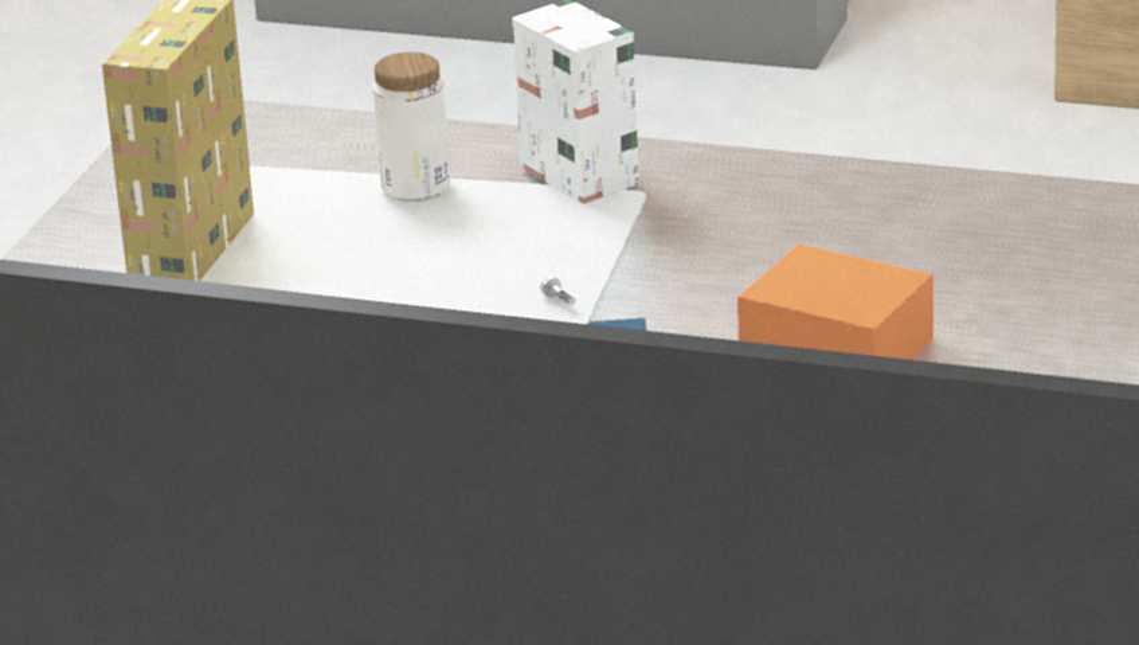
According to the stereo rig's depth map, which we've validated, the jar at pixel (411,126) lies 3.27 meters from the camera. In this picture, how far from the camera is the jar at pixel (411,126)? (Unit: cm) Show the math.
Depth ≈ 327.0 cm, as given
There's nothing to calculate: the depth is 327.0 cm.
